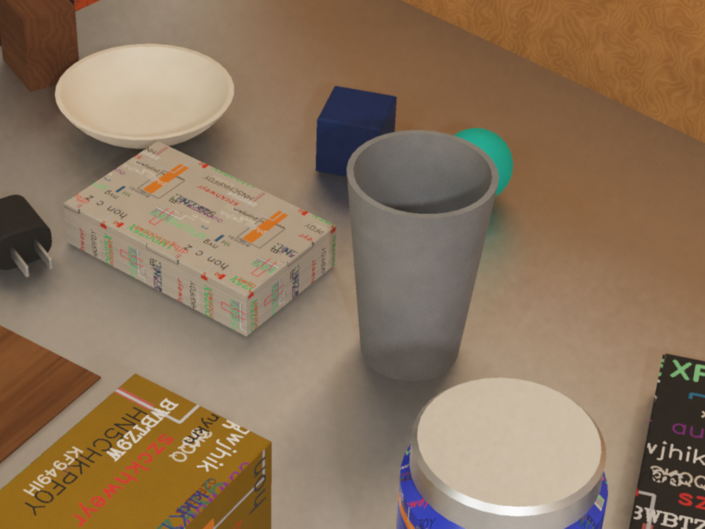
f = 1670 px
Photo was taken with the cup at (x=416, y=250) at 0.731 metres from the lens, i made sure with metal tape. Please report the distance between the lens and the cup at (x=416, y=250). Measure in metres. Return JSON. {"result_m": 0.731}
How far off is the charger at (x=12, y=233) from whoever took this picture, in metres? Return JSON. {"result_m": 0.832}
